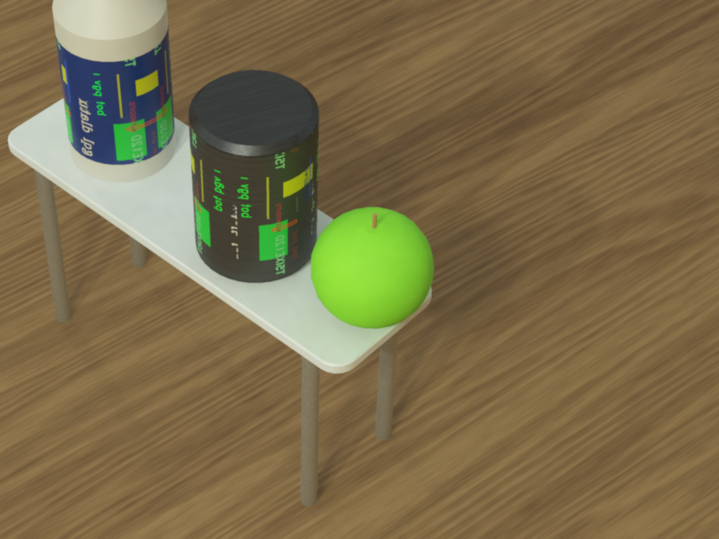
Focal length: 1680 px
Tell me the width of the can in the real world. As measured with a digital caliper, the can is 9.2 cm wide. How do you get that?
Actual size ≈ 9.2 cm (as stated)
Answer: 9.2 cm
